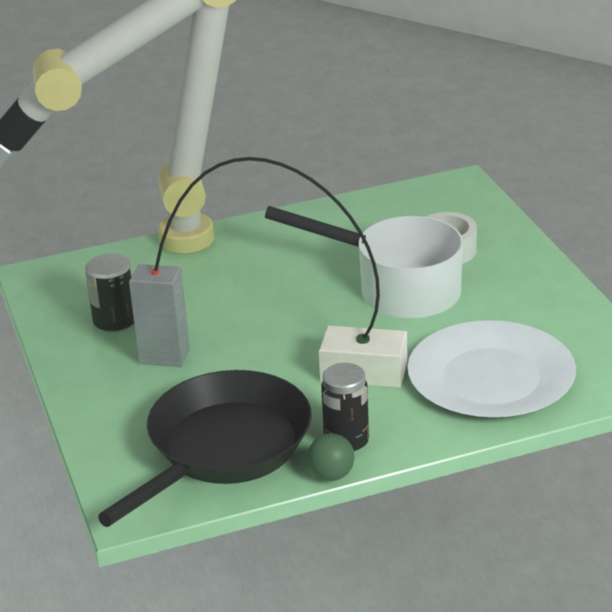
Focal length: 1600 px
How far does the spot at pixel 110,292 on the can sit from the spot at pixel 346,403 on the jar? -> I get 50 cm.
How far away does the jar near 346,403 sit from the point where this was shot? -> The depth is 225 cm.
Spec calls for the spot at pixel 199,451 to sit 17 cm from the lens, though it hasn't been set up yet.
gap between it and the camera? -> 232 cm, roughly.
